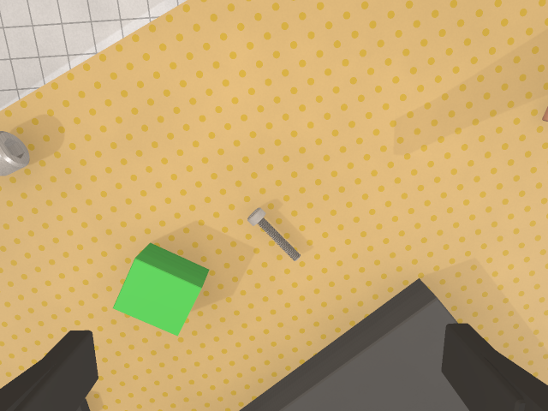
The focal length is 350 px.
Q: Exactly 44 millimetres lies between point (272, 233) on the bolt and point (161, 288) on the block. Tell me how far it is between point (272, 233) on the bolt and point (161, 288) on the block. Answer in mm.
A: 44
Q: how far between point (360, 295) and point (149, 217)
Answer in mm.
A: 89
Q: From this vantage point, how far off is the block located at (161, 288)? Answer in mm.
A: 123
